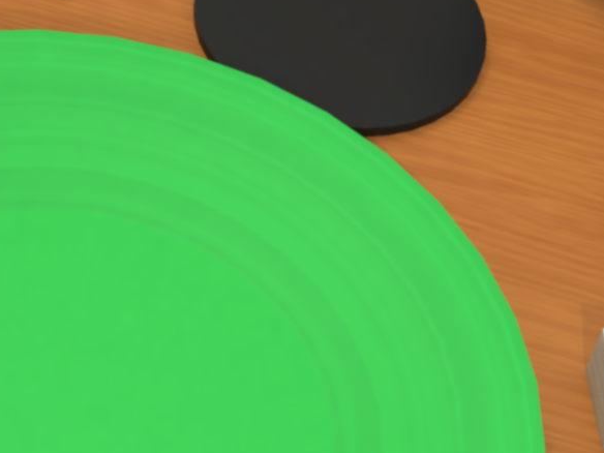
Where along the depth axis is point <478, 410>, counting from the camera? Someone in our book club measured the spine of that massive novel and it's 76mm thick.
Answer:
594mm.
